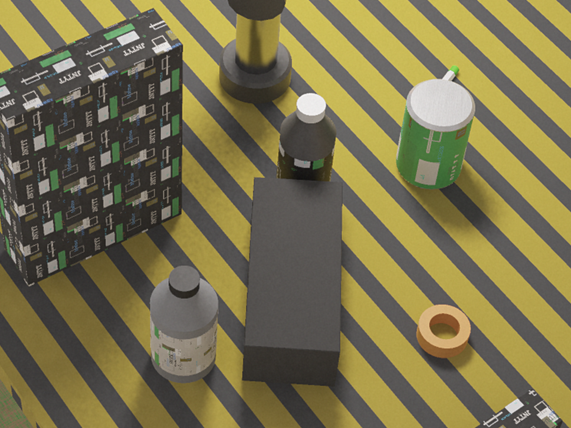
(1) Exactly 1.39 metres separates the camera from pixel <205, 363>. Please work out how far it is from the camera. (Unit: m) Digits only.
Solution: 1.39
